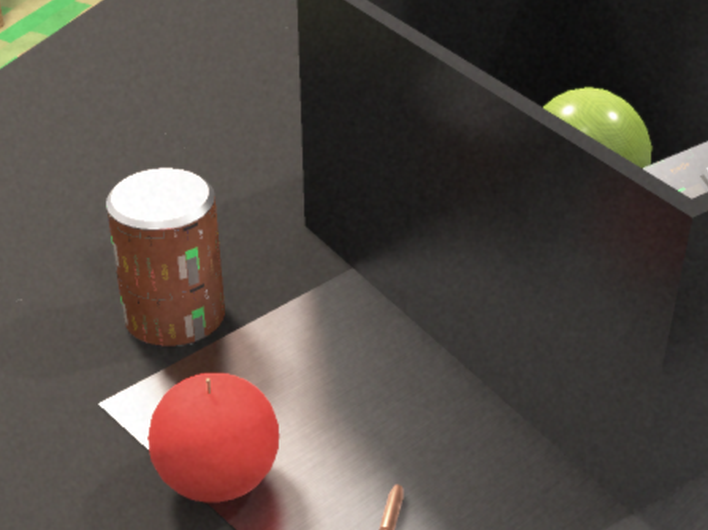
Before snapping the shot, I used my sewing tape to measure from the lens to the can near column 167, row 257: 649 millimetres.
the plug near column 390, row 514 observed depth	575 millimetres
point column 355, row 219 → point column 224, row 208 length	120 millimetres
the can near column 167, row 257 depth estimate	649 millimetres
